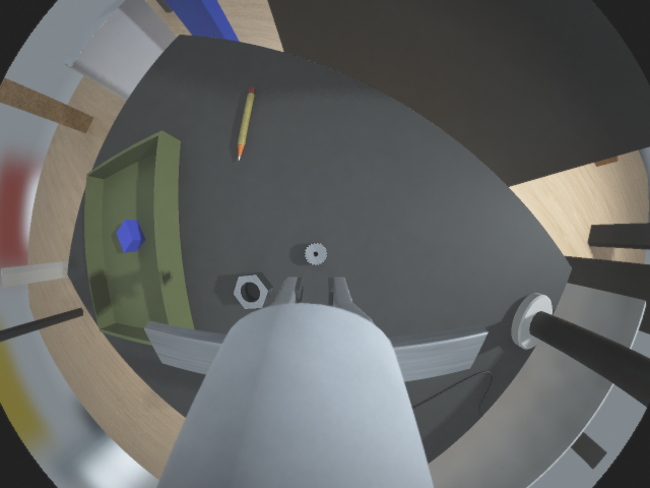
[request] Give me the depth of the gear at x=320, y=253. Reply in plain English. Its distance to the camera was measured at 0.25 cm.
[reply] Roughly 0.246 m. The 0.25 cm figure must have the wrong number or unit.
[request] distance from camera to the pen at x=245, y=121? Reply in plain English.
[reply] The depth is 0.248 m.
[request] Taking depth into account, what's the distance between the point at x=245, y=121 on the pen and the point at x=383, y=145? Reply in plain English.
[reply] 0.178 m or so.
